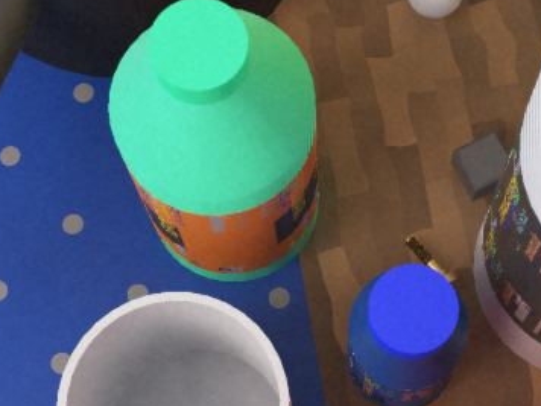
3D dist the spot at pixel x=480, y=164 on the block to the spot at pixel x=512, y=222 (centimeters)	11.2
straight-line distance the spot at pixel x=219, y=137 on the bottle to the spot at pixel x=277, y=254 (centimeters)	12
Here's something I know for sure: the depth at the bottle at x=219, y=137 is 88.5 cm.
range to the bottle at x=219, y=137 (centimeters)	88.5
